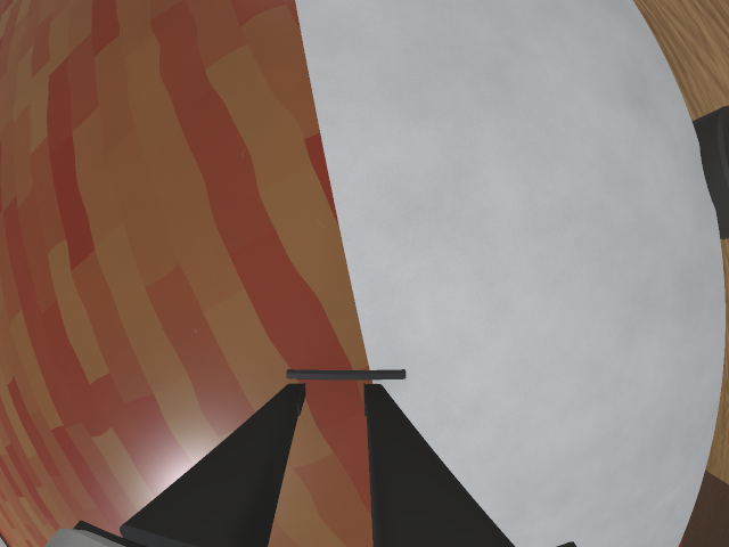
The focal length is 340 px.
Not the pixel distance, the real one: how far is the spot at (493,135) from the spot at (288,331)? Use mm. Roughly 121 mm
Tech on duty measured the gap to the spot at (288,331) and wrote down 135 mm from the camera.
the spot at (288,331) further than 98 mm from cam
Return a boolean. True
